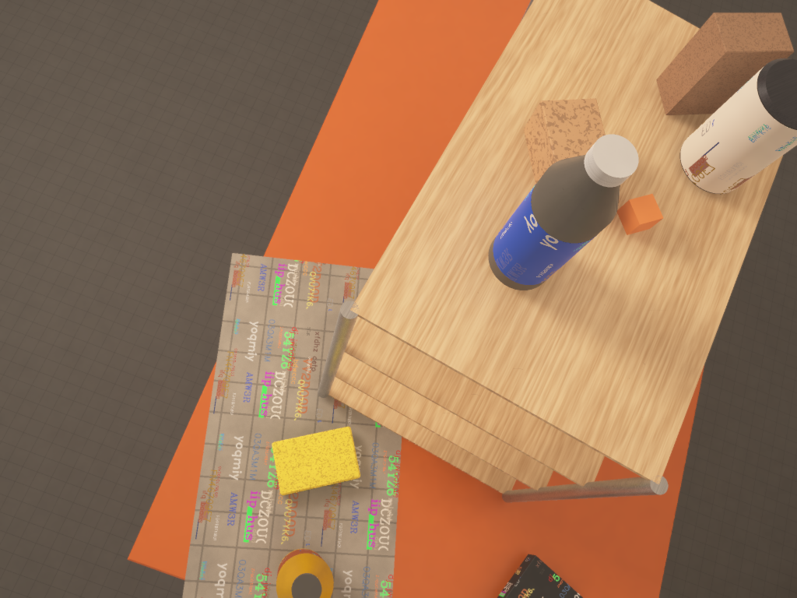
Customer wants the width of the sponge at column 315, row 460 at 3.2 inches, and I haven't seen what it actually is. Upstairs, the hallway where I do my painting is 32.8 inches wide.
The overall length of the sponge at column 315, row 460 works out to 4 inches.
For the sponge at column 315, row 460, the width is 2.6 inches.
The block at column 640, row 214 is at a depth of 23.8 inches.
